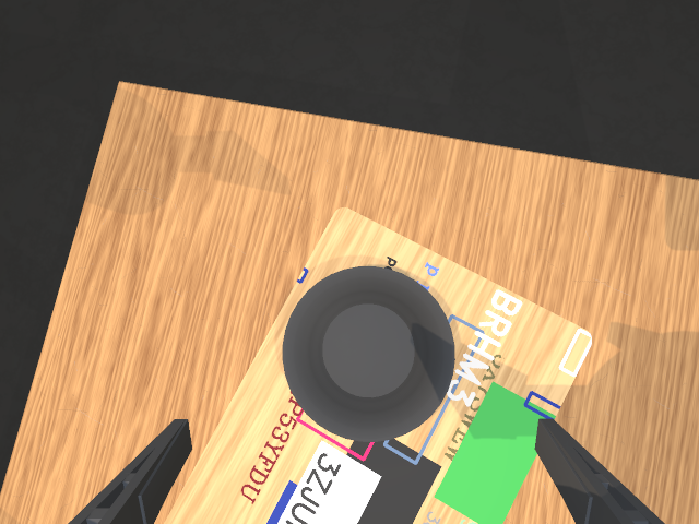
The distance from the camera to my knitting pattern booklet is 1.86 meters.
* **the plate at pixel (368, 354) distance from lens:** 0.36 meters.
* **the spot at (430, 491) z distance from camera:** 0.35 meters.
